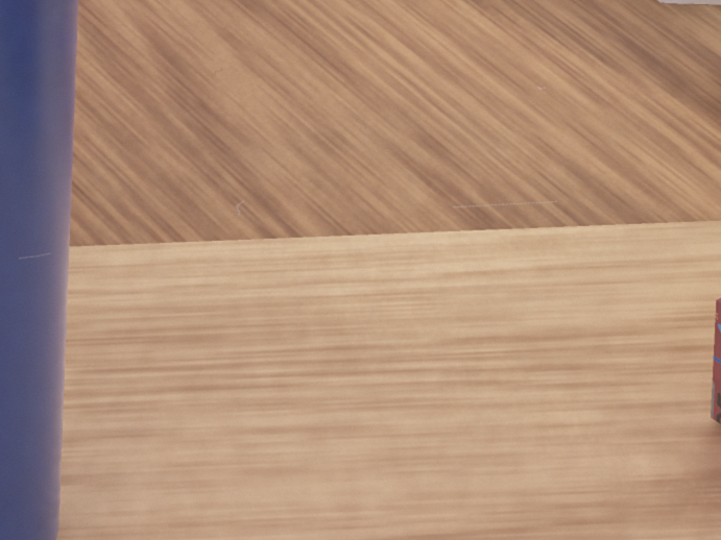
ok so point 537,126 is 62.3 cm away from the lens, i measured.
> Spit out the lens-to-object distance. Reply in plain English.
It's 62.3 cm away.
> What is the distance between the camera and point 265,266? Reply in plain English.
The camera is 55.9 cm from point 265,266.
